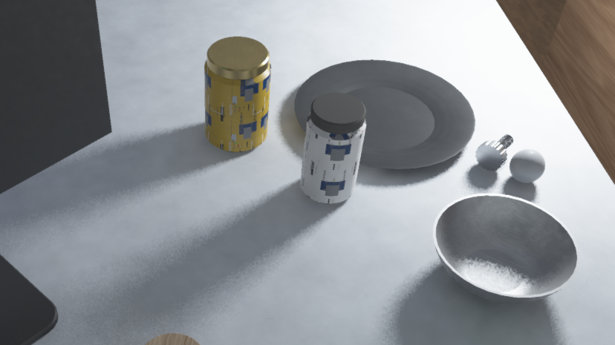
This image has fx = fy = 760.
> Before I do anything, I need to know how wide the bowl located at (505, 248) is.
Approximately 15 cm.
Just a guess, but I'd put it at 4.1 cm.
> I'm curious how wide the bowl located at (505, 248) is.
15 cm
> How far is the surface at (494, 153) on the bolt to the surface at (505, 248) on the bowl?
Roughly 14.5 cm.
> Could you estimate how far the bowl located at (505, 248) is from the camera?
88.8 cm, roughly.
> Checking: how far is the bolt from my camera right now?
I'd say 96.6 cm.
